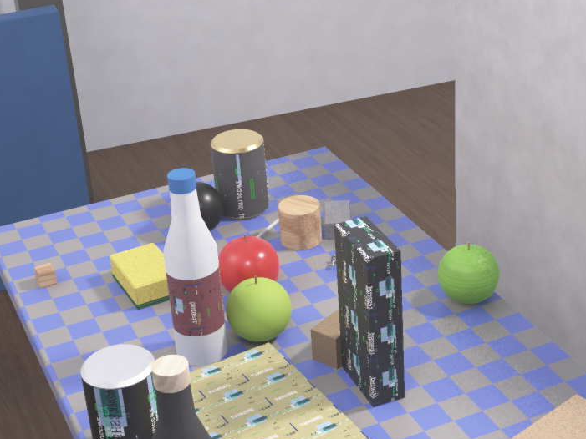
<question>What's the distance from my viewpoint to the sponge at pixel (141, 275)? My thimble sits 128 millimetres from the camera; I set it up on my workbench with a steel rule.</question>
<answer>1504 millimetres</answer>
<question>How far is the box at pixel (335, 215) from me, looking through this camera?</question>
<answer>1625 millimetres</answer>
